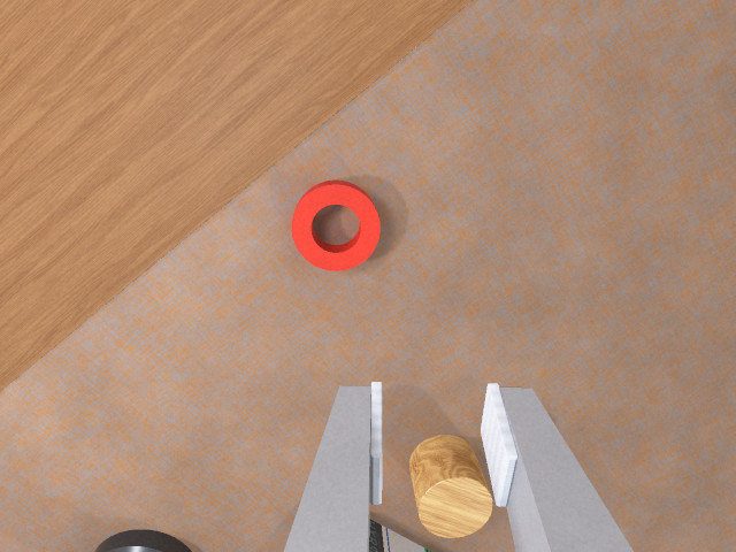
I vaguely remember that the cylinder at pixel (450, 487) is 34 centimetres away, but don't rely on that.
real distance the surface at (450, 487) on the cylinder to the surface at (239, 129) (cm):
90
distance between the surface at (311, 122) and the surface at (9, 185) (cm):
64.2
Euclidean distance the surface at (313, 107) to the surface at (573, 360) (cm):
83.2
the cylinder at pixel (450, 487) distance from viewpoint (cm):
36.7
